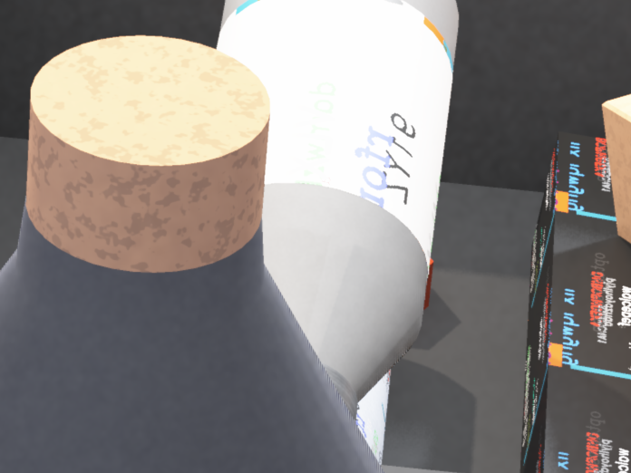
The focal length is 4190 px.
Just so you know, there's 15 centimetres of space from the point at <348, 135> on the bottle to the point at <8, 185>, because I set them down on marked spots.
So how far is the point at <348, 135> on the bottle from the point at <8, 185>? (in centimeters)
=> 15 centimetres
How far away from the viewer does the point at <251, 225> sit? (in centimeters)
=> 38.1 centimetres
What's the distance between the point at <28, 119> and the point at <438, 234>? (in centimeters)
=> 8 centimetres
